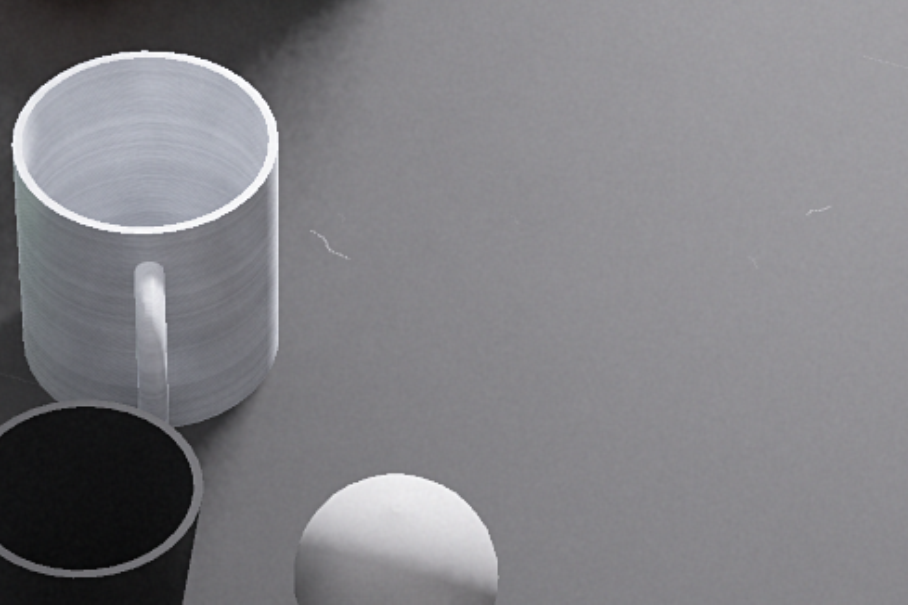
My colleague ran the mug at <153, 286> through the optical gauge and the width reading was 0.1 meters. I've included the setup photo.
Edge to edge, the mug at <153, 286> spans 0.1 meters.
